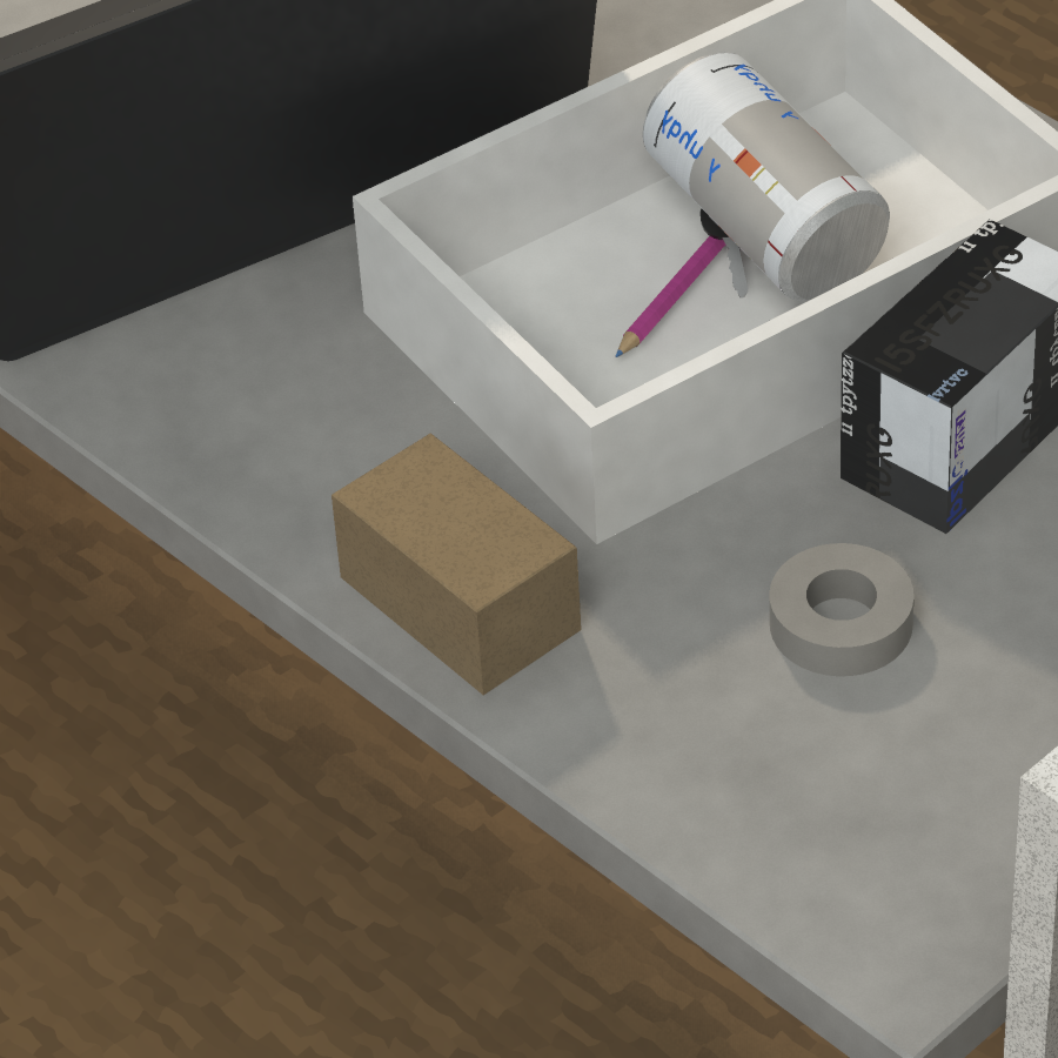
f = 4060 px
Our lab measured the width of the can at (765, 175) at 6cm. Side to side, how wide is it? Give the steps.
Actual span ≈ 6.0 cm (your figure)
No estimate is needed, so the answer is 6.0 cm.
